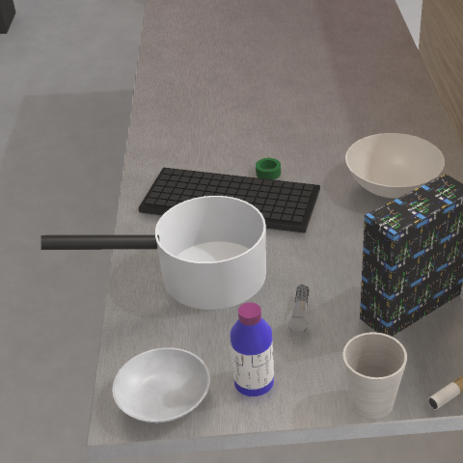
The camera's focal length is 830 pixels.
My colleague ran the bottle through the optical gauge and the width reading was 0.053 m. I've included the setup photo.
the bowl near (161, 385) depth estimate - 1.145 m
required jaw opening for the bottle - 0.053 m
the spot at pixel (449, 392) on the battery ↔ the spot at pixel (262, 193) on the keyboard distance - 0.533 m
